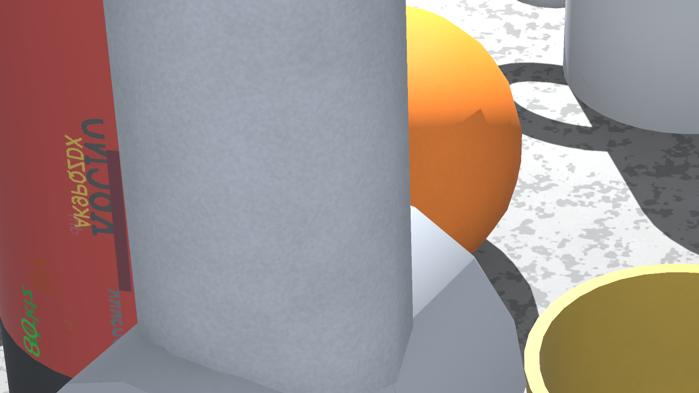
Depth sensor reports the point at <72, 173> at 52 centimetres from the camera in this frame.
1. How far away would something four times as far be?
208 centimetres.
